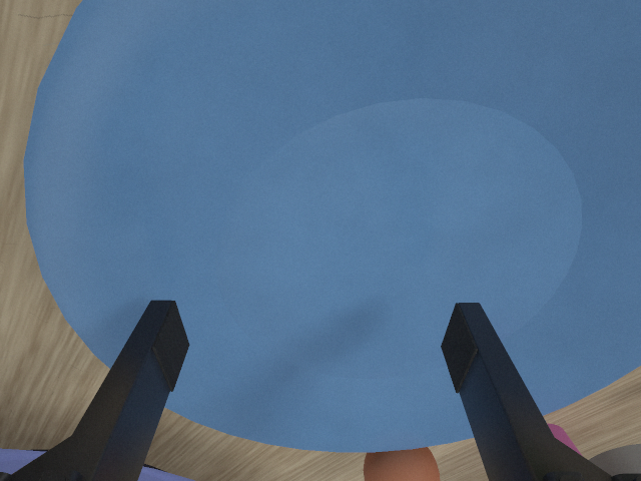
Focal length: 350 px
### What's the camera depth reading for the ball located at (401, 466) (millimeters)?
The camera is 188 mm from the ball located at (401, 466).

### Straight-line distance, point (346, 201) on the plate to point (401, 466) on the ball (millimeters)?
156 mm or so.

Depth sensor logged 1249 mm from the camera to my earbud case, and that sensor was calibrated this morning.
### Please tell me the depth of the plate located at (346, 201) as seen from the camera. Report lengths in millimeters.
Its depth is about 113 mm.

